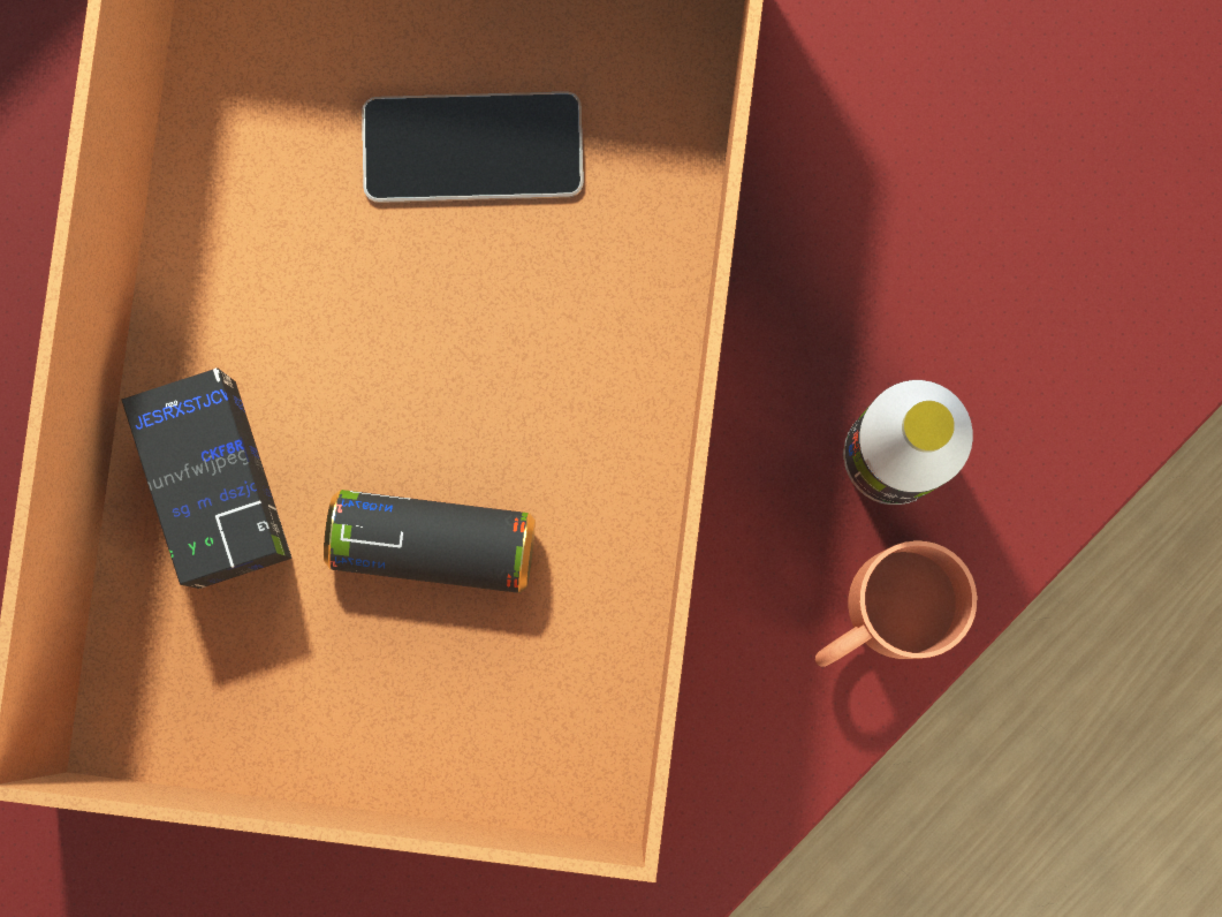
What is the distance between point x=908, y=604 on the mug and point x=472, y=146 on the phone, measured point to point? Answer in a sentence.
The Euclidean distance from point x=908, y=604 on the mug to point x=472, y=146 on the phone measures 0.42 meters.
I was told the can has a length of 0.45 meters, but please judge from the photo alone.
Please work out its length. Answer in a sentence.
Along its longest axis, the can measures 0.13 meters.
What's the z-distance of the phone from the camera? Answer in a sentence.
In camera coordinates, the phone has a depth of 1.81 meters.
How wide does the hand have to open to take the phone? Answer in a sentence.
The physical width of the phone comes out to 0.07 meters.
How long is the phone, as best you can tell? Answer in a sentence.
The true length of the phone, not its pixel size, is 0.15 meters.
